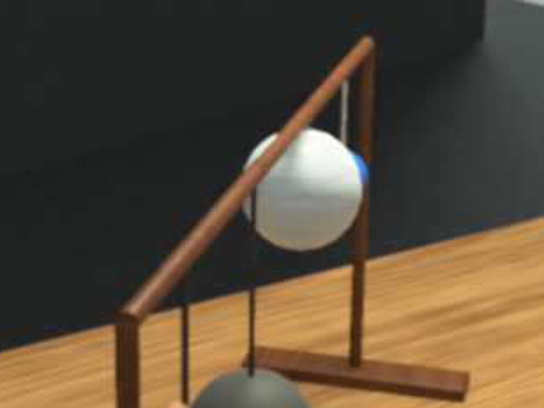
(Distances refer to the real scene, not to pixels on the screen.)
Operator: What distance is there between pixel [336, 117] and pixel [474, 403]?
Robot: ~368.9 cm
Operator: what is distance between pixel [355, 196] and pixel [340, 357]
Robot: Looks like 28.3 cm.
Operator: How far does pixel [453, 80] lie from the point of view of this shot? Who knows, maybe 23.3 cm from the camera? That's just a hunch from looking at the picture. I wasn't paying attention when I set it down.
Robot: It's 516.2 cm away.
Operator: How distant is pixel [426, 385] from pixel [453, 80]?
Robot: They're about 421.9 cm apart.
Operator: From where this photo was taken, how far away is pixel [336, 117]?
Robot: 467.9 cm.
